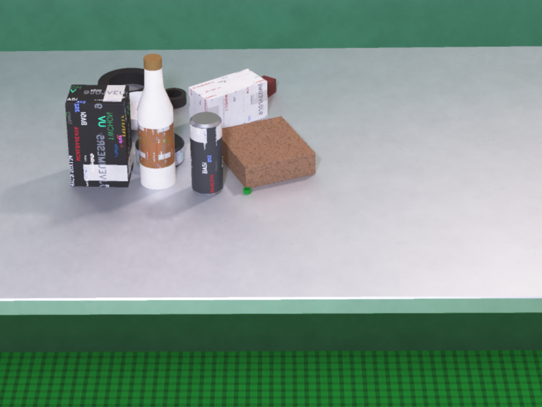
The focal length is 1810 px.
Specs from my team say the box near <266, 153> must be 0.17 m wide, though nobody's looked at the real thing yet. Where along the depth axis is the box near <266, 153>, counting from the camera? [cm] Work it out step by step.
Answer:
True span ~ 14.4 cm
Endpoints: (223, 160), (306, 143)
Span in pixels = sqrt((306 - 223)**2 + (160 - 143)**2) = 85 px
Distance = focal length * true span / span in pixels = 1810 * 14.4 / 85 = 306.6 cm
